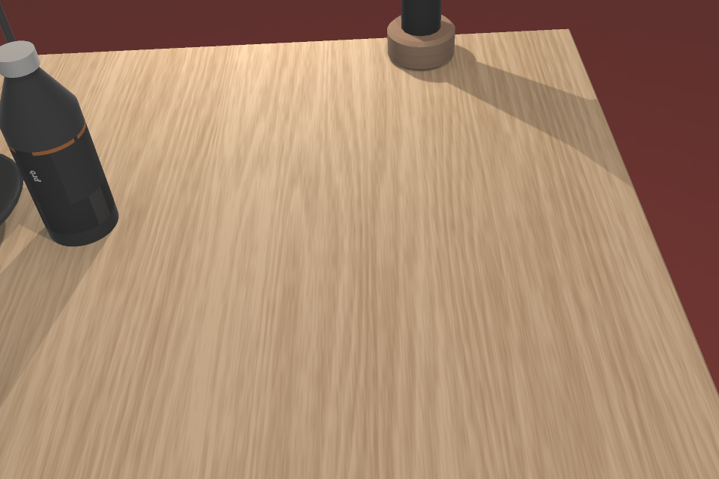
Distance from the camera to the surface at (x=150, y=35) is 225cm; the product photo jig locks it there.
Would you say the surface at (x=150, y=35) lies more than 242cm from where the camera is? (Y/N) N
